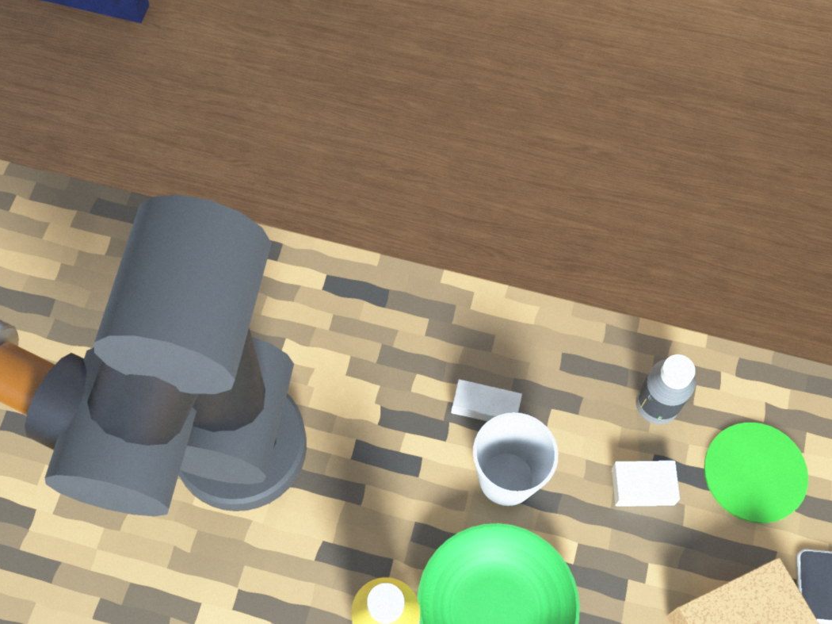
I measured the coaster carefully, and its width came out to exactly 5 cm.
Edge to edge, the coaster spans 5 cm.
